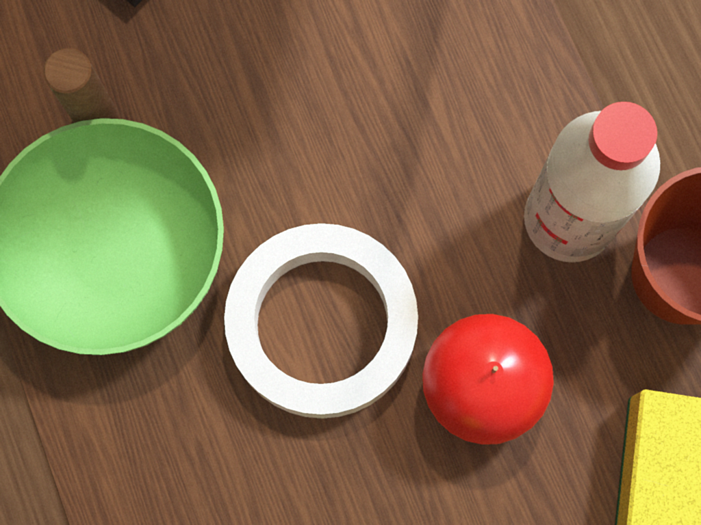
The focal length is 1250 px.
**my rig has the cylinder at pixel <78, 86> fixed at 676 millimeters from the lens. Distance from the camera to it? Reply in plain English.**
Depth: 676 millimeters.

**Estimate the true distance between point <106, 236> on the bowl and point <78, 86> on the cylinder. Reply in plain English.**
Straight line: 100 millimeters.

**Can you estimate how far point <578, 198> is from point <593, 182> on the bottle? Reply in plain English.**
I get 15 millimeters.

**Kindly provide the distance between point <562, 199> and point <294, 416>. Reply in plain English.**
202 millimeters

